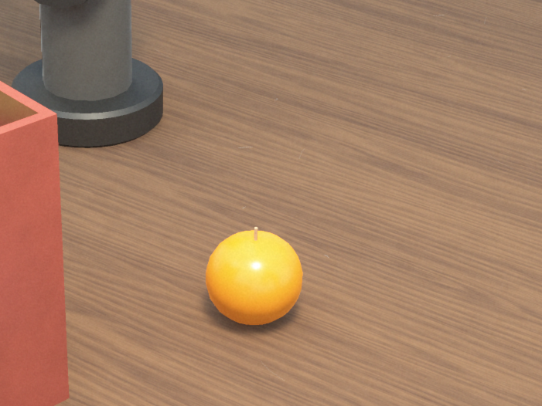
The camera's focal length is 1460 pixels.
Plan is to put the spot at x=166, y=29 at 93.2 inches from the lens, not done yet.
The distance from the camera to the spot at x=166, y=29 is 61 inches.
